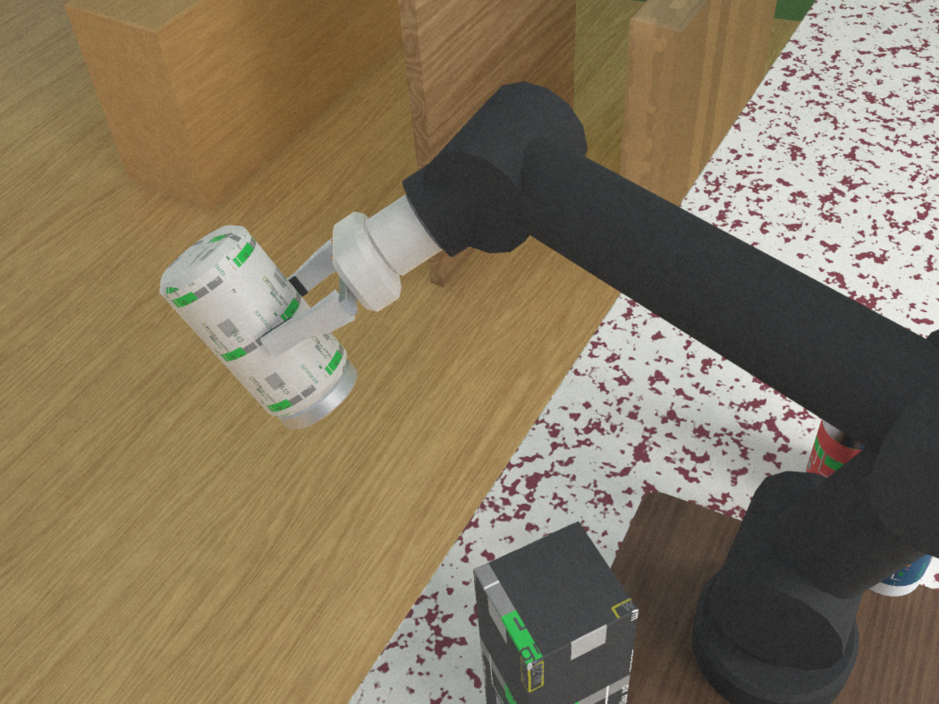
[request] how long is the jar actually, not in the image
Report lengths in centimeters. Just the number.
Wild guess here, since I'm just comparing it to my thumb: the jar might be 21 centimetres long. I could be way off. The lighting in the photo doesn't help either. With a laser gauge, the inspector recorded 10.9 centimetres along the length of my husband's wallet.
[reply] 16
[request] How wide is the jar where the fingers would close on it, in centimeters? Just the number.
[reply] 7.5
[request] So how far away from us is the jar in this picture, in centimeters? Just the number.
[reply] 73.7
